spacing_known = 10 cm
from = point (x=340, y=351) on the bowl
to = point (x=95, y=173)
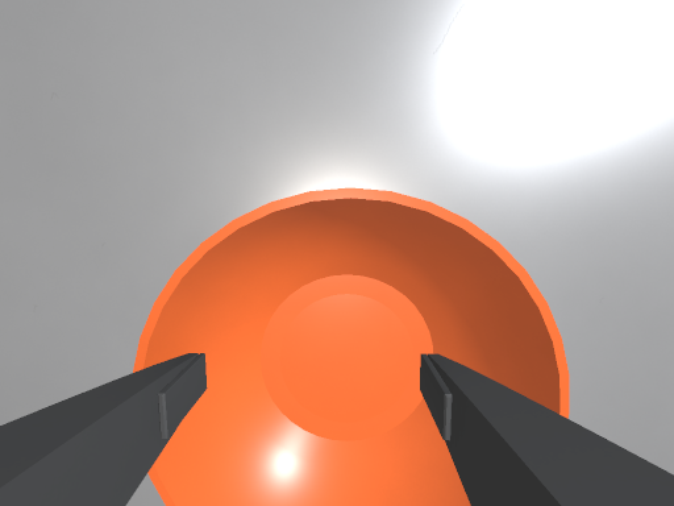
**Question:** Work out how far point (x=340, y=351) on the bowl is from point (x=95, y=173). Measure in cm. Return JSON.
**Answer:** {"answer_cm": 10}

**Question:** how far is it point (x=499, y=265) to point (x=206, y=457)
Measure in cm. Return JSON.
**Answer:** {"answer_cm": 10}

